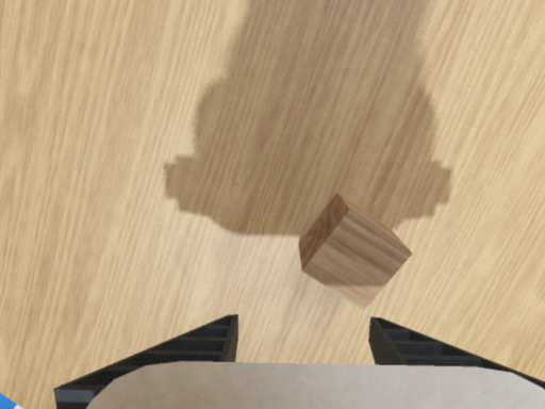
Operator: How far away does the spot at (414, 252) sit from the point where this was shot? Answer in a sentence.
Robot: The distance from the camera to the spot at (414, 252) is 18.3 cm.
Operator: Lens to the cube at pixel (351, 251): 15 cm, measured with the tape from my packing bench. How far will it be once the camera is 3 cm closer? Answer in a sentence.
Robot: Going by the figure you gave, it's 12 cm.
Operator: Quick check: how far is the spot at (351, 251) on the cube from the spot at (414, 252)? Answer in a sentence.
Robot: Going straight from the spot at (351, 251) on the cube to the spot at (414, 252) covers 5 cm.
